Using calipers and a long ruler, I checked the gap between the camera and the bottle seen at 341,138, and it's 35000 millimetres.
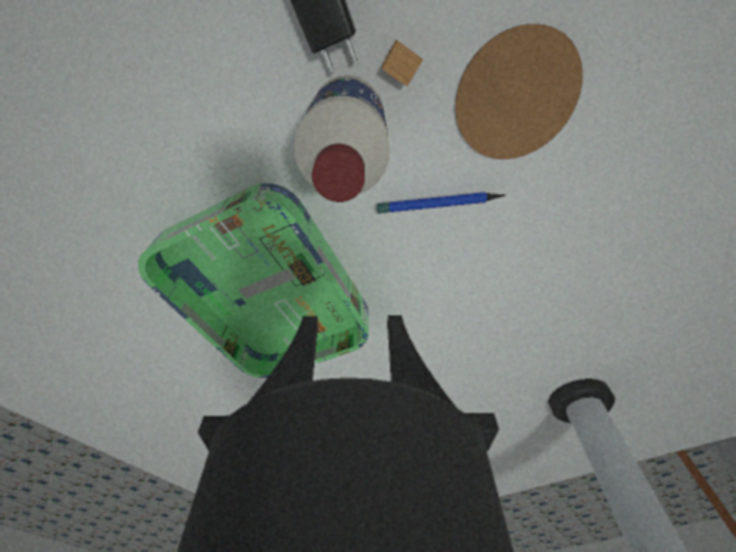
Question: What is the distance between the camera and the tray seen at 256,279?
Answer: 414 millimetres

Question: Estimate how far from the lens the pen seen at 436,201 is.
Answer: 349 millimetres

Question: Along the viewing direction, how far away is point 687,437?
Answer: 632 millimetres

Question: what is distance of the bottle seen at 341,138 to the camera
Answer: 35000 millimetres can't be right. It looks like about 206 millimetres.

